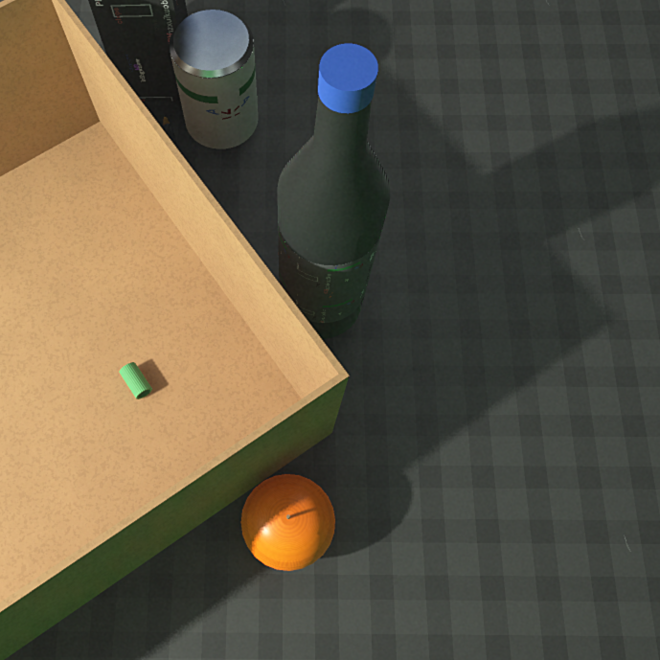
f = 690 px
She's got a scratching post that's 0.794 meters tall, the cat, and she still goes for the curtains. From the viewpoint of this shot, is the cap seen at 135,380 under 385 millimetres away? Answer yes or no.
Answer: no
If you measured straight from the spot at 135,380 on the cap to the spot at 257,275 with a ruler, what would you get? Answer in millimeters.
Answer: 177 millimetres
